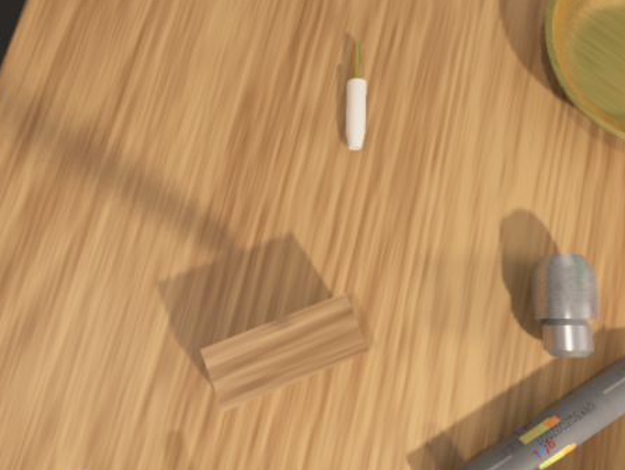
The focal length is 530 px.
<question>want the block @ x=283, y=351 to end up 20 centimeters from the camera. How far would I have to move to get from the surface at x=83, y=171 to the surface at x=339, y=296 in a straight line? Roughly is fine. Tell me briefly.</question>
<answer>About 11 centimeters apart.</answer>
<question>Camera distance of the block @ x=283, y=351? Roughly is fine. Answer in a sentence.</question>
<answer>I'd estimate 18 centimeters.</answer>
